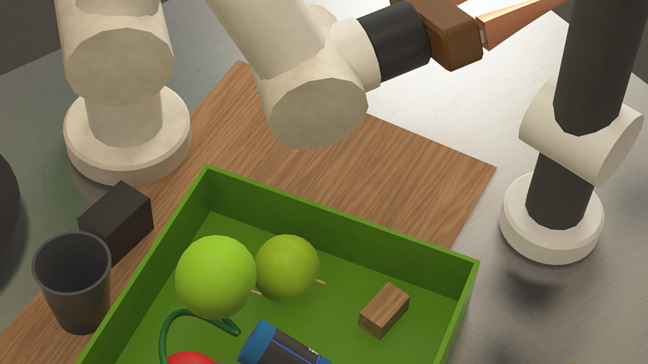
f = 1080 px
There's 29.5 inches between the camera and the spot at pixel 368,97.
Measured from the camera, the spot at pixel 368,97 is 29.5 inches away.
